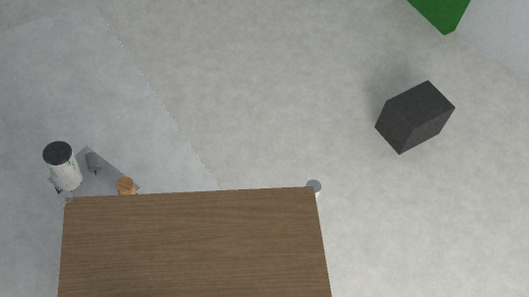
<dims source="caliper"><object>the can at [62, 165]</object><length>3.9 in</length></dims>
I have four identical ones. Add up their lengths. That would be 15.6 in.
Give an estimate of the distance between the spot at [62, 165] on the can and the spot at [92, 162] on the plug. I get 3.5 in.
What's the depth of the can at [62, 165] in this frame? That's 36.5 in.
